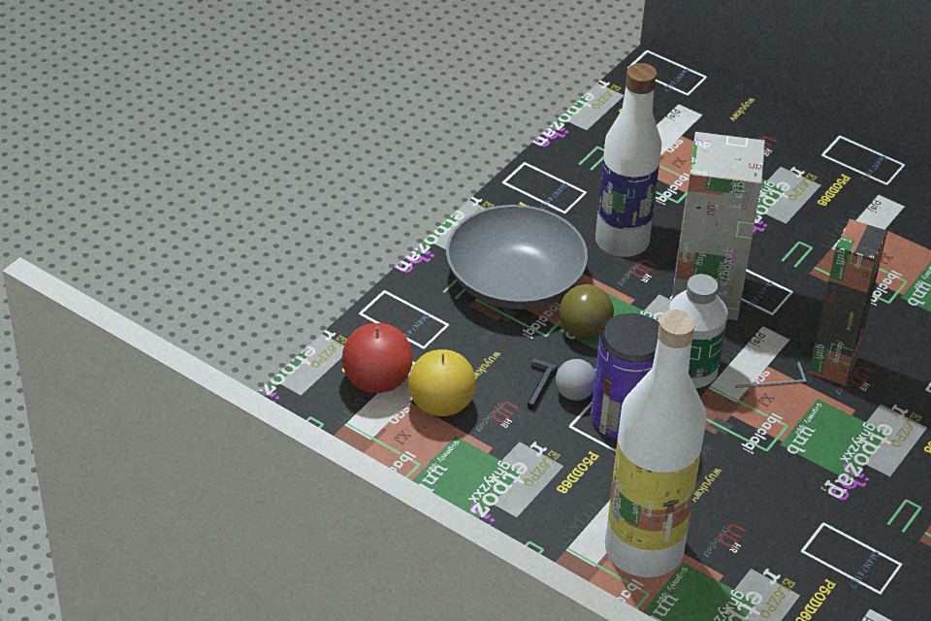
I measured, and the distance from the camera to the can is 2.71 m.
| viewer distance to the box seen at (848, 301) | 2.8 m |
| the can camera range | 2.71 m |
